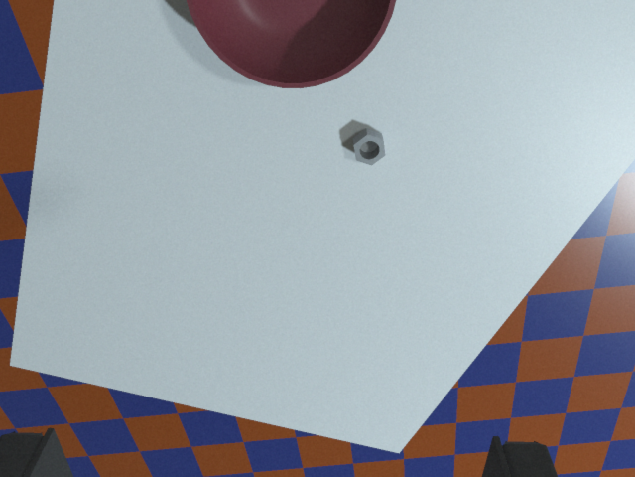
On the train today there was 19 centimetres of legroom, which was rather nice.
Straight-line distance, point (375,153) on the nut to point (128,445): 39 centimetres.
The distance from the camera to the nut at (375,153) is 36.2 centimetres.
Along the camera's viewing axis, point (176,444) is 54.7 centimetres out.
